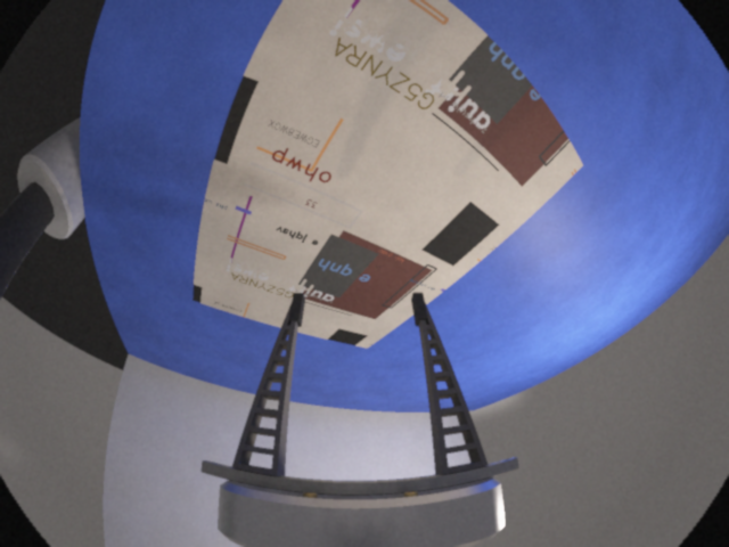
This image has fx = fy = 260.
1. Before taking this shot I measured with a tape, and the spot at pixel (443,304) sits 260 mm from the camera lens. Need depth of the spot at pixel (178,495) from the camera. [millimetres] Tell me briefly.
277 mm from the camera.
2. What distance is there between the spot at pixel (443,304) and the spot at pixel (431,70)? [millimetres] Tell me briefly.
I get 215 mm.
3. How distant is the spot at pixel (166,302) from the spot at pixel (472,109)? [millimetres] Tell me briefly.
I get 328 mm.
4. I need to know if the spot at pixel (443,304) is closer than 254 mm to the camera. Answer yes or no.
No
